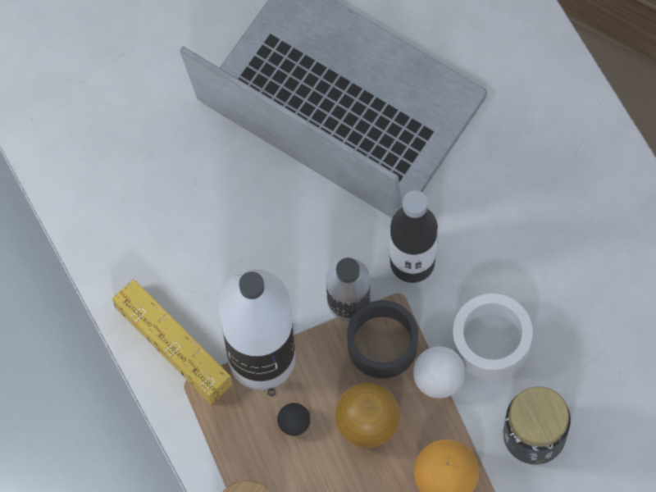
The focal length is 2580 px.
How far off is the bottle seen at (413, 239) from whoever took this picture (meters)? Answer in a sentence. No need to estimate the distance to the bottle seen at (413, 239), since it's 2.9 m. You said it's 2.9 m.
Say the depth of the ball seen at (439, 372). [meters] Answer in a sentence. The depth is 2.9 m.
